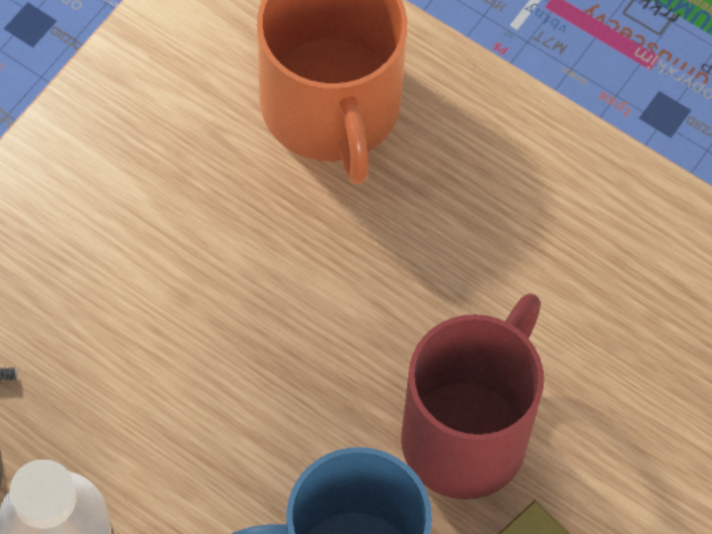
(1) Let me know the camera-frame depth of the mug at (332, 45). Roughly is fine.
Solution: 129 cm
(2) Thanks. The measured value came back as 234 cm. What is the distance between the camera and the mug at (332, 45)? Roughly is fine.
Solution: 234 cm
